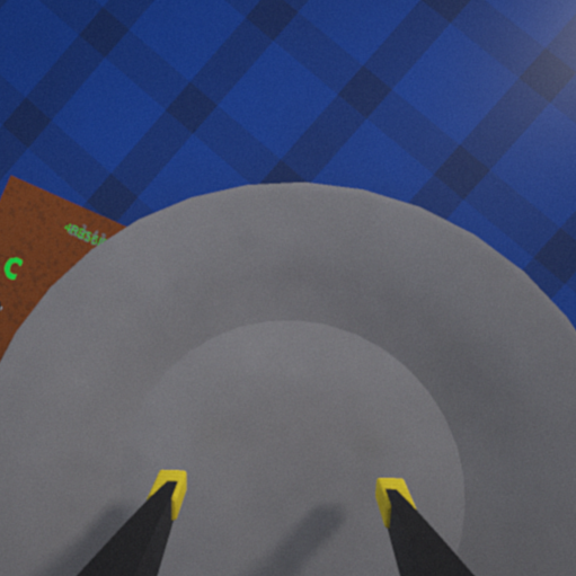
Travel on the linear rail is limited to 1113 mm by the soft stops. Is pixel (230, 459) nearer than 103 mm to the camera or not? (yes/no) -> No
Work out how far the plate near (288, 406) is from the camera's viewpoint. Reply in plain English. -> The scene depth at the plate near (288, 406) is 163 mm.
